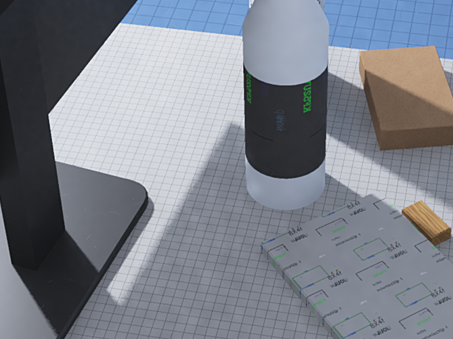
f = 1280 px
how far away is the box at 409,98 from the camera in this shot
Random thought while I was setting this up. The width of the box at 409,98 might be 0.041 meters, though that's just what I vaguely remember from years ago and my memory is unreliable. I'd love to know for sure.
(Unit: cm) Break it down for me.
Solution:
Real span ≈ 8.8 cm
Endpoints: (369, 108), (449, 87)
Apparent span = sqrt((449 - 369)^2 + (108 - 87)^2) = 83 px
Distance from the camera = focal length * real span / apparent span = 1280 * 8.8 / 83 = 135.7 cm
